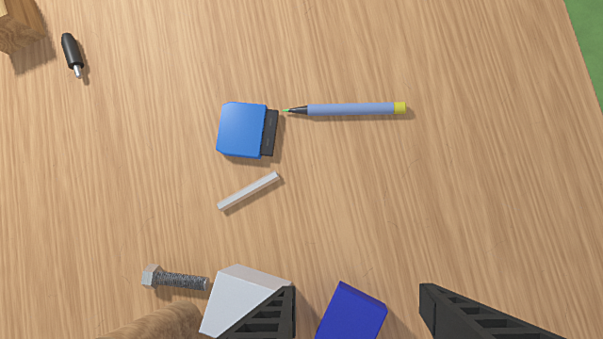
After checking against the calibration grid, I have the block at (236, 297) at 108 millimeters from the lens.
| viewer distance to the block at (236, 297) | 108 millimeters |
